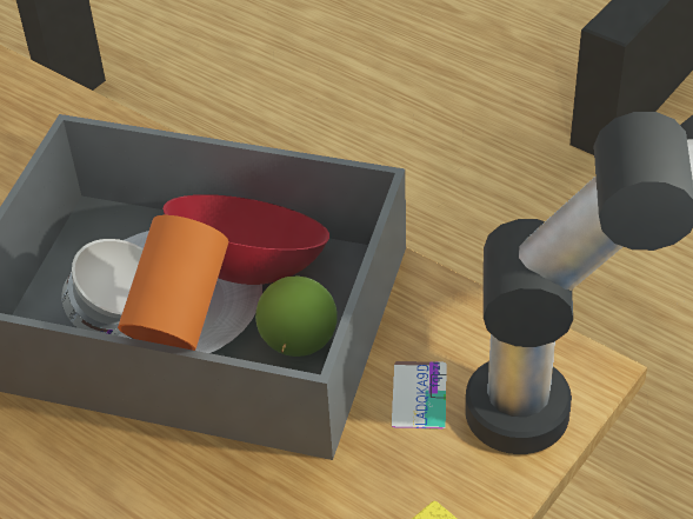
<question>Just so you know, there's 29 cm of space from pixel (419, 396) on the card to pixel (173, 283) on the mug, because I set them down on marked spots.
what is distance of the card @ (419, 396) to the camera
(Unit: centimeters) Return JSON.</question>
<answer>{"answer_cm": 142}</answer>
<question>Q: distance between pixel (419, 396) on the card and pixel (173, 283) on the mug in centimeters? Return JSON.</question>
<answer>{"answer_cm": 29}</answer>
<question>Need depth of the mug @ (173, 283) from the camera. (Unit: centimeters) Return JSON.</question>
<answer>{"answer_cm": 129.1}</answer>
